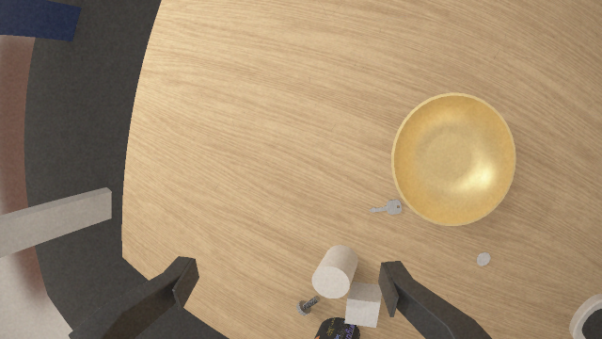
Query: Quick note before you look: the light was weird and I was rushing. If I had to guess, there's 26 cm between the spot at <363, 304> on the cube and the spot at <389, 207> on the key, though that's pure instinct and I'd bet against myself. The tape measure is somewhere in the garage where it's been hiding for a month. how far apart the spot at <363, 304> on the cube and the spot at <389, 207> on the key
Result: 12.9 cm
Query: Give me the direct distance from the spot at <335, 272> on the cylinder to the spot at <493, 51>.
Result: 33 cm
